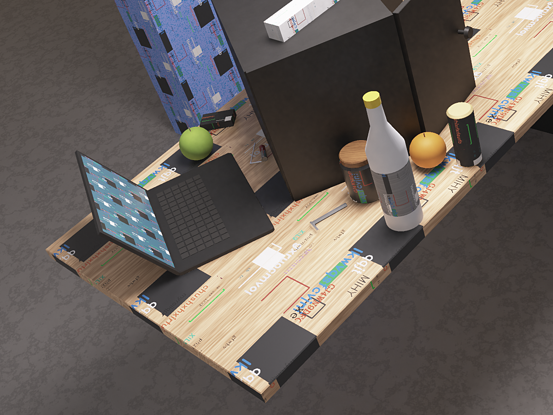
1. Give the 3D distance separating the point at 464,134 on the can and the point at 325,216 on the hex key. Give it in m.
0.33 meters.
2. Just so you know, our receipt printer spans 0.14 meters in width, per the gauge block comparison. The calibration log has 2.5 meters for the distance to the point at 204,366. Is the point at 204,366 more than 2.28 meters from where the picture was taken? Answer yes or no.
Yes.
